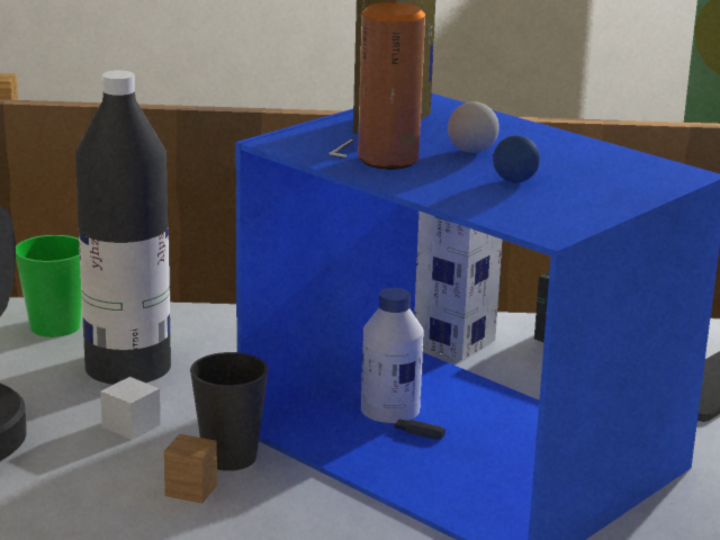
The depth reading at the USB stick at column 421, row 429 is 1.5 m.
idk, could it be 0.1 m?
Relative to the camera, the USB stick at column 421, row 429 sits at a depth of 1.5 m.
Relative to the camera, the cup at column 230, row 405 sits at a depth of 1.4 m.
